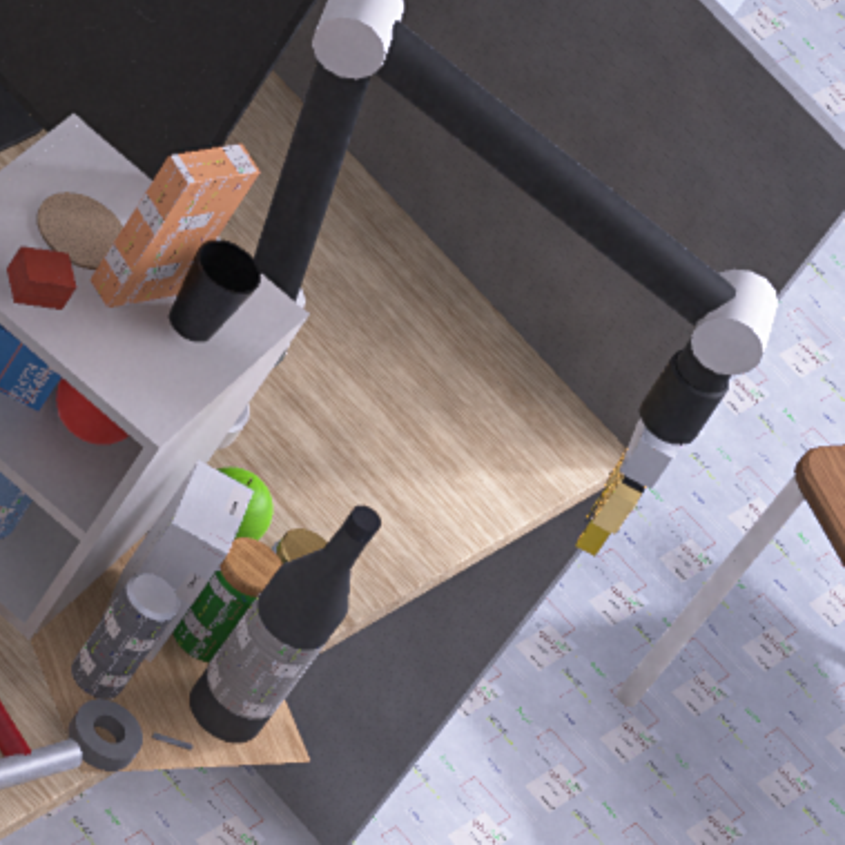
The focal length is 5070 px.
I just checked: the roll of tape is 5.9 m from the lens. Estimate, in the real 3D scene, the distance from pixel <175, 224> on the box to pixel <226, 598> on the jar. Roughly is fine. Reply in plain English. It comes to 0.5 m.
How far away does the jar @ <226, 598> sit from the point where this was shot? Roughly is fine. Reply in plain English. 6 m.
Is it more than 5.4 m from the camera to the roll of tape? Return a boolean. true
